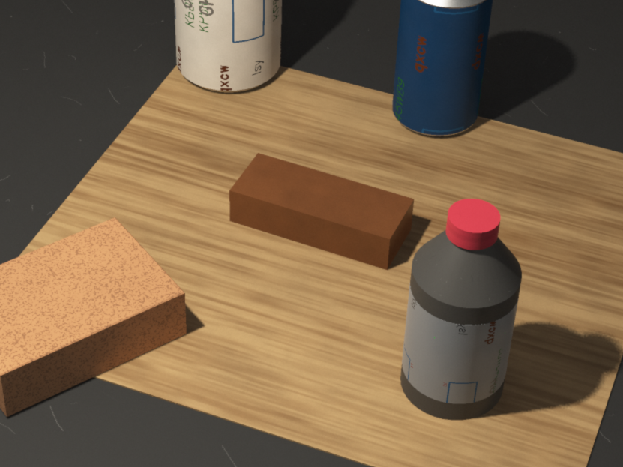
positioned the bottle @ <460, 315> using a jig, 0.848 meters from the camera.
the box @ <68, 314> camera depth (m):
0.911
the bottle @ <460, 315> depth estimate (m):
0.848
